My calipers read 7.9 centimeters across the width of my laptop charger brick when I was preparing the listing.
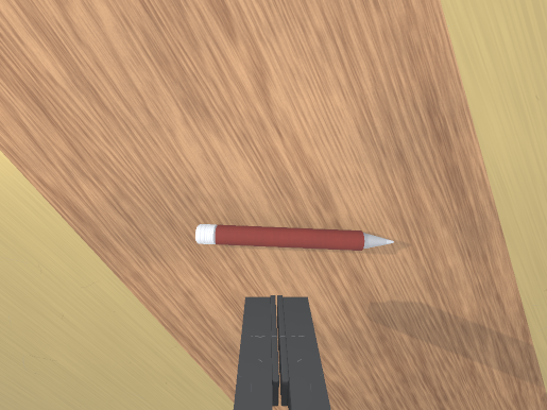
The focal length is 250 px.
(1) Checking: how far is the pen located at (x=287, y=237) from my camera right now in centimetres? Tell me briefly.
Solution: Looks like 13.3 cm.
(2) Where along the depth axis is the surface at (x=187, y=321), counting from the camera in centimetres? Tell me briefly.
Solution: Roughly 17 cm from the viewpoint.
